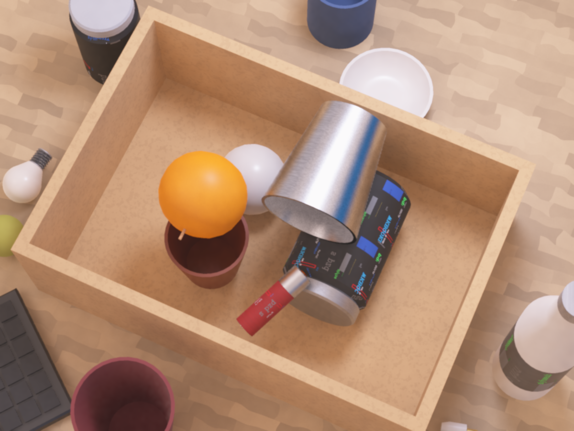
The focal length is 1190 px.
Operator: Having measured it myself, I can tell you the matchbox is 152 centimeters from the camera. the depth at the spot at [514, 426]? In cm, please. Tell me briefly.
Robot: The depth is 109 centimeters.
